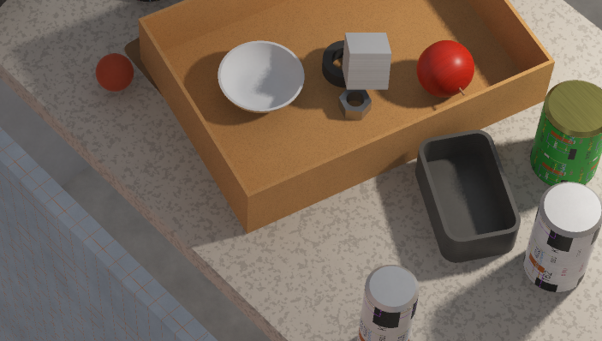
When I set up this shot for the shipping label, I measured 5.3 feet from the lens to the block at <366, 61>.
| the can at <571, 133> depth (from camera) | 5.1 feet. |
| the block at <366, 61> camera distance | 5.3 feet. |
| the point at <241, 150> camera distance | 5.3 feet. |
